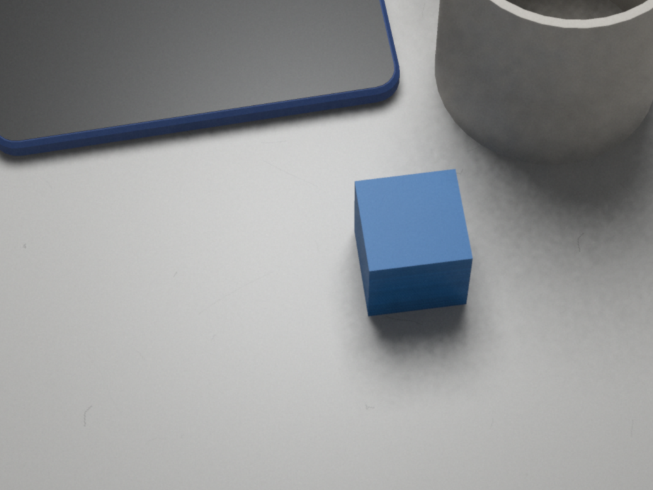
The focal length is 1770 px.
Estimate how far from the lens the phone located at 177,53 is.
About 61.3 centimetres.
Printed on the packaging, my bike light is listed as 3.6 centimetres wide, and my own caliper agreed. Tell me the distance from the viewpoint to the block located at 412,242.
About 55.1 centimetres.
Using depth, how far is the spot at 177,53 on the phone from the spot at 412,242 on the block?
About 12 centimetres.
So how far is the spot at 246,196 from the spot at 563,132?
About 10.8 centimetres.
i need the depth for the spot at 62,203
About 59.6 centimetres.
